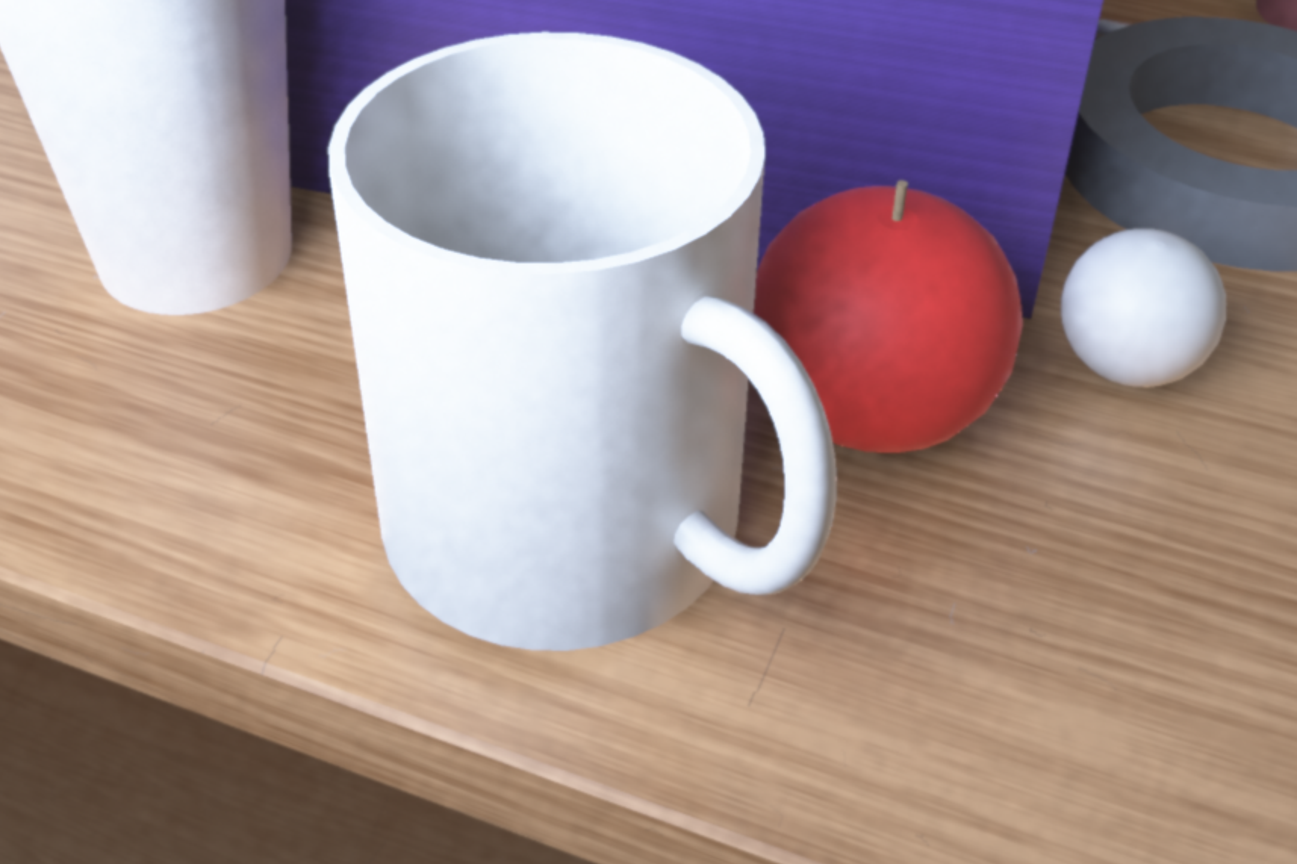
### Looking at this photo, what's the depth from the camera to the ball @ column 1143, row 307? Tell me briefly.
40 cm from the camera.

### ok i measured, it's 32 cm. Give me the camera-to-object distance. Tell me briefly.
32 cm.

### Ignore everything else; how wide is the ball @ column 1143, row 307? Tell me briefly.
3 cm wide.

